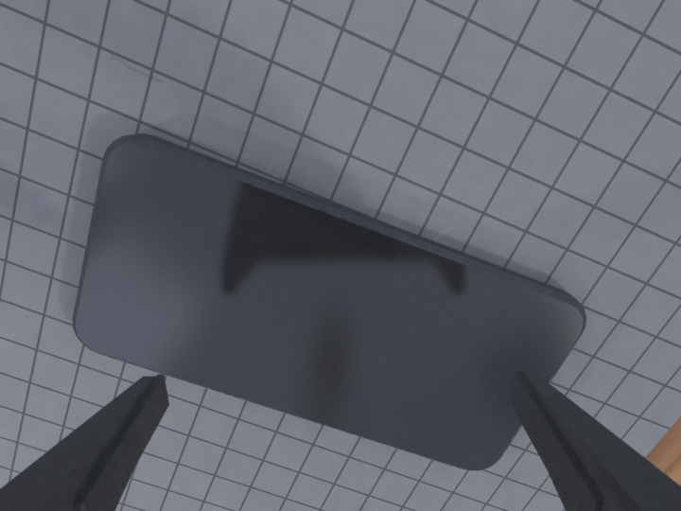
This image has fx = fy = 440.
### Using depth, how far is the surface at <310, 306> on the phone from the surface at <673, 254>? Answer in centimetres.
Around 11.6 centimetres

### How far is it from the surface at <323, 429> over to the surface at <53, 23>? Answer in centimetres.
Around 15.4 centimetres

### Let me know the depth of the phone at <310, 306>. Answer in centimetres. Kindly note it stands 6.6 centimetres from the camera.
6.6 centimetres

